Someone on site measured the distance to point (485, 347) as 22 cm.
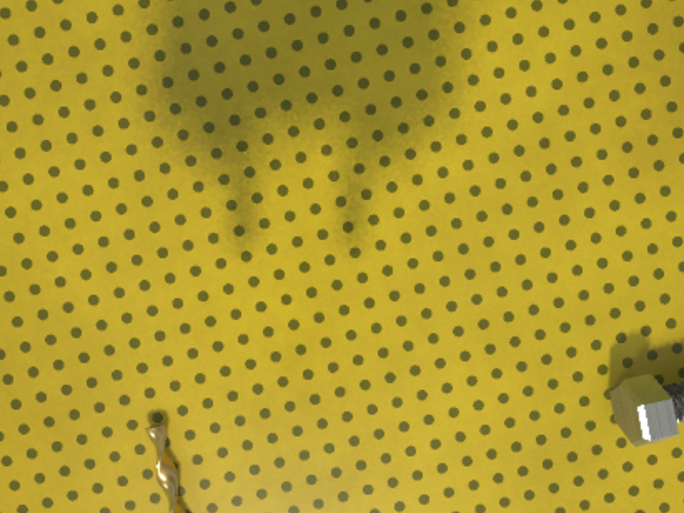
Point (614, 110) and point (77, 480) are 22.3 cm apart.
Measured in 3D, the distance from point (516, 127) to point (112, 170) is 13.7 cm.
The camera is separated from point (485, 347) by 22 cm.
